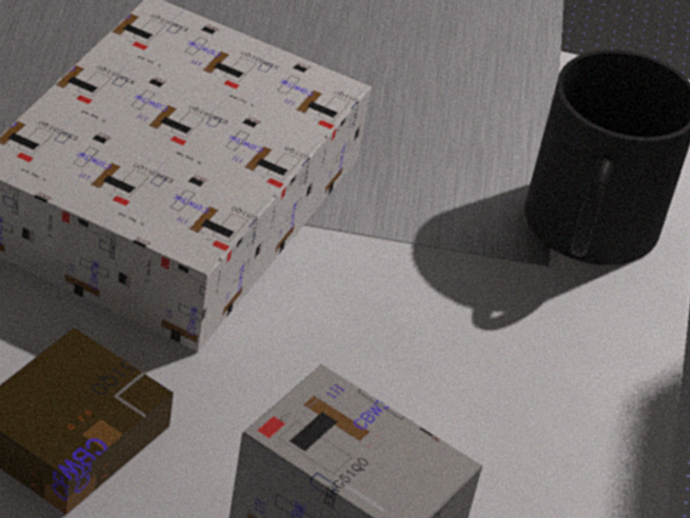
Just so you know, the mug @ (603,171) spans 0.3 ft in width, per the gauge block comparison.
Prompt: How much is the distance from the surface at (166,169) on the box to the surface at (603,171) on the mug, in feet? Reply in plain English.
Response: I get 0.9 ft.

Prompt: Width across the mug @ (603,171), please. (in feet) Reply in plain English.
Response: 0.3 ft, as you mentioned.

